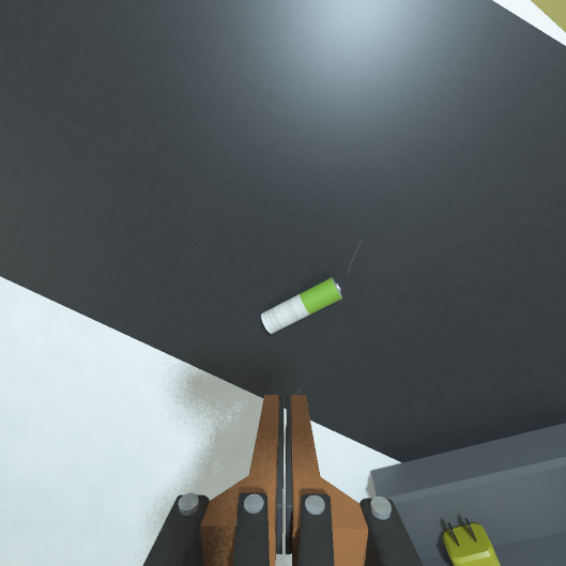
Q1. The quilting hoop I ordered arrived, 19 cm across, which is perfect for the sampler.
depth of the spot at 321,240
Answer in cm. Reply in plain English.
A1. It's 20.7 cm away.

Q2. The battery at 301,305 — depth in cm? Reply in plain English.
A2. About 20.6 cm from the camera.

